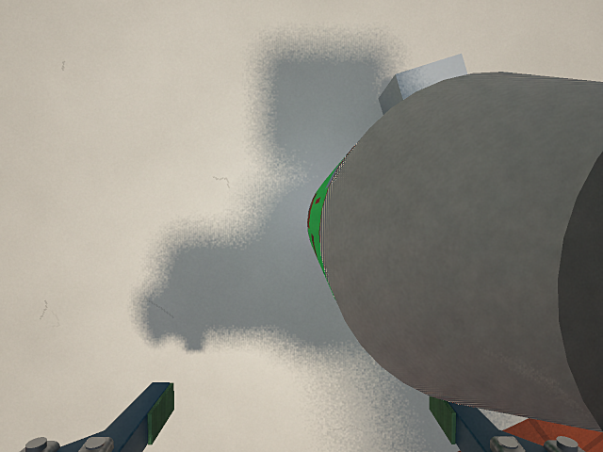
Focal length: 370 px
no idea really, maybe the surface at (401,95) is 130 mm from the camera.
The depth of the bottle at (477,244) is 33 mm.
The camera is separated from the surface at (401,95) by 140 mm.
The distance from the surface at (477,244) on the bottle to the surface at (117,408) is 191 mm.
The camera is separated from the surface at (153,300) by 171 mm.
